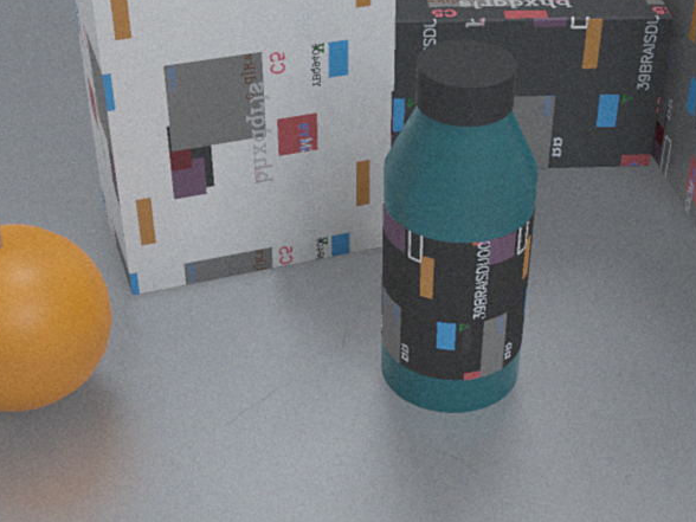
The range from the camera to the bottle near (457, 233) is 40 centimeters.
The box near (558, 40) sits 53 centimeters from the camera.
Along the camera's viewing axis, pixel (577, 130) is 55 centimeters out.
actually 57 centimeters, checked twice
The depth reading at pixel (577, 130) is 57 centimeters.
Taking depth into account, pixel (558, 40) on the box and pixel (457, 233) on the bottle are 17 centimeters apart.
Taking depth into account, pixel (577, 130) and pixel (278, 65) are 16 centimeters apart.
